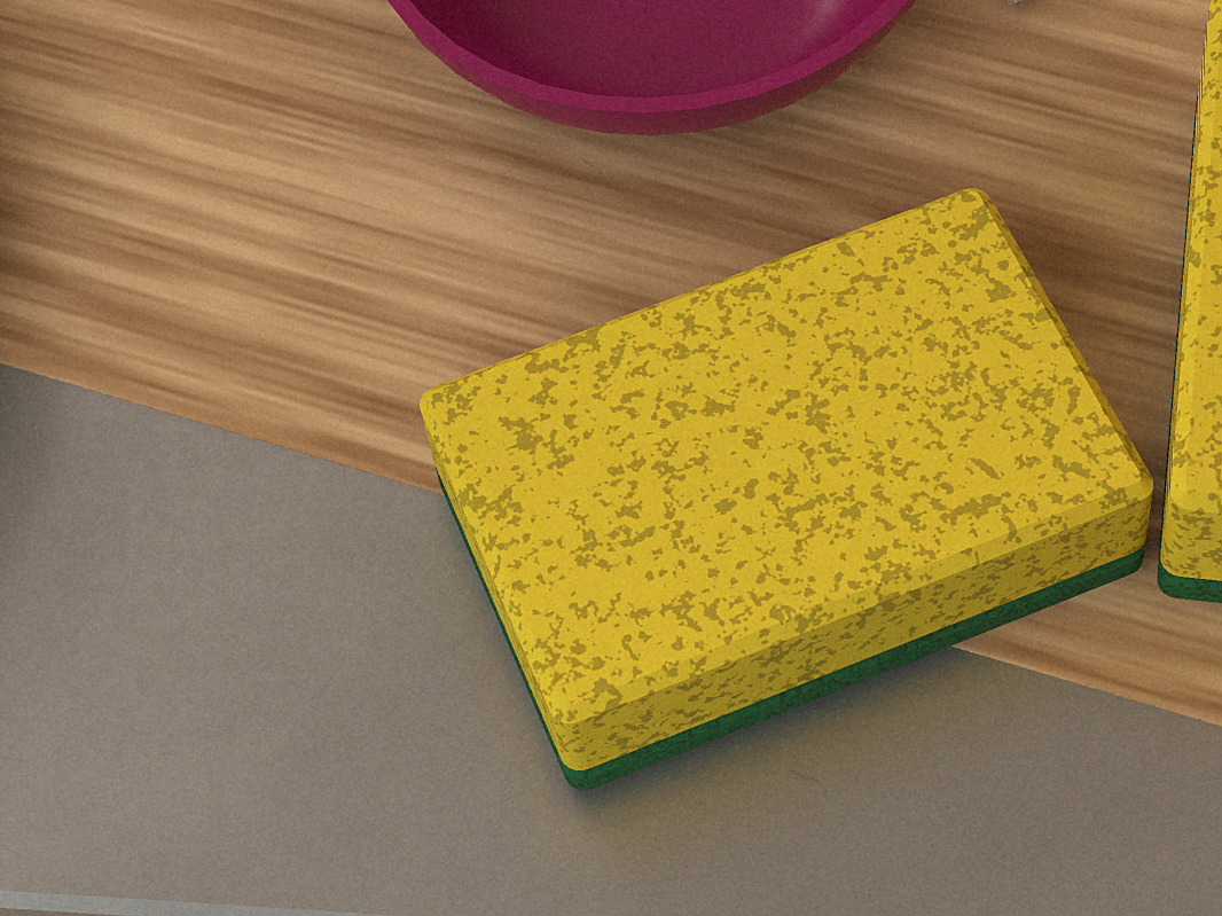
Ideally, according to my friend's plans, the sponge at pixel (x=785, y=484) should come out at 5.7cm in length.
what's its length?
close to 9.7cm

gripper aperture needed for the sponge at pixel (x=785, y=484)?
It's about 6.6cm across.

